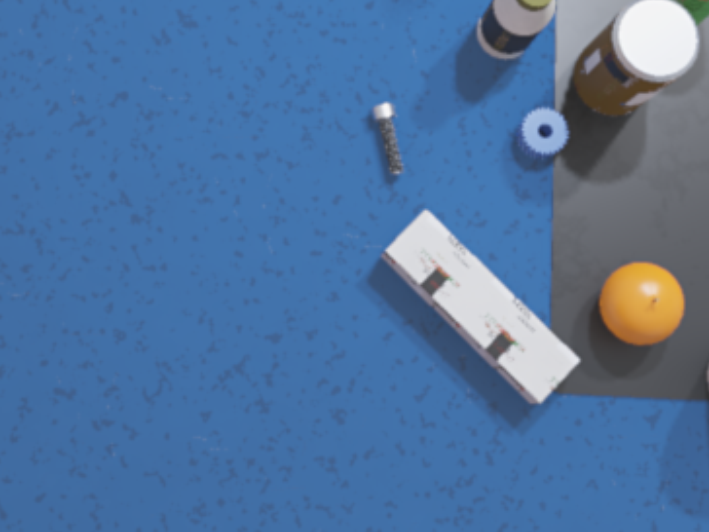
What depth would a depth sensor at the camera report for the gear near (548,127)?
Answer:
1045 millimeters.
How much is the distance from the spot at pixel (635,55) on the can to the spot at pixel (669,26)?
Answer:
35 millimeters.
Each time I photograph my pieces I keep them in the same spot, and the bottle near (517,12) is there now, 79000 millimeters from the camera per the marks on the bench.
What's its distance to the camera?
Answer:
79000 millimeters can't be right. It looks like about 971 millimeters.
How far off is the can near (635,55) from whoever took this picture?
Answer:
946 millimeters.
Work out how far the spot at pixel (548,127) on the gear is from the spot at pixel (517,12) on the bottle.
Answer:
114 millimeters.
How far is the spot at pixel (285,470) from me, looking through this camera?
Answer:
1014 millimeters.
